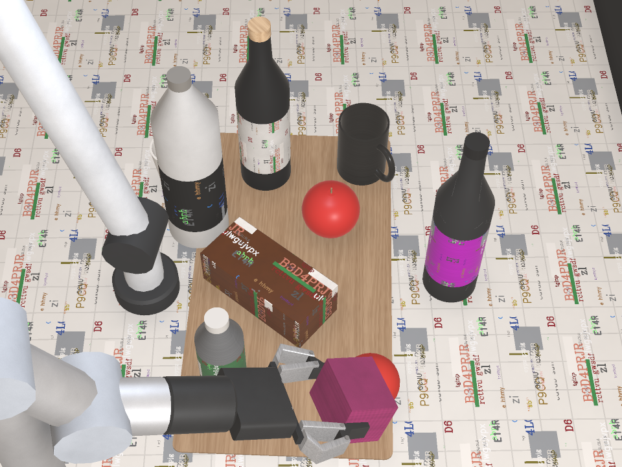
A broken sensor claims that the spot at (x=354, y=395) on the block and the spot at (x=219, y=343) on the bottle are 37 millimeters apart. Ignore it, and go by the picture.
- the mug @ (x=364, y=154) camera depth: 1541 millimeters
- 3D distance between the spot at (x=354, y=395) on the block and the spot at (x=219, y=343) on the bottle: 287 millimeters
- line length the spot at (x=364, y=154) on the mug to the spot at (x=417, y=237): 145 millimeters
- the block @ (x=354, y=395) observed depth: 1052 millimeters
